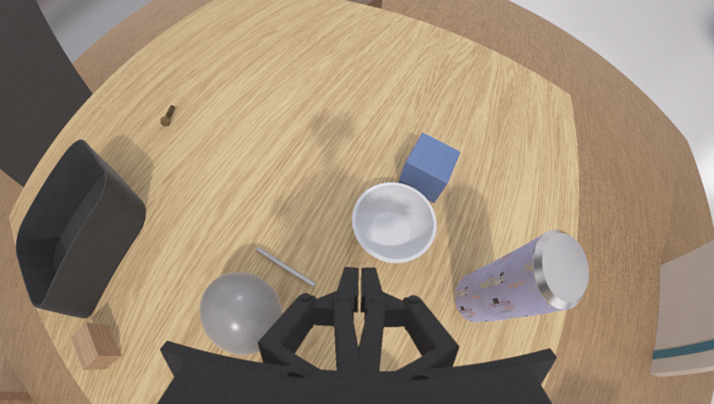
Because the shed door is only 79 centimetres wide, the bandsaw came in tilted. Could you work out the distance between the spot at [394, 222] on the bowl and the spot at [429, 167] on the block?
About 6.7 centimetres, straight-line.
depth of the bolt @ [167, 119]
Close to 31.9 centimetres.
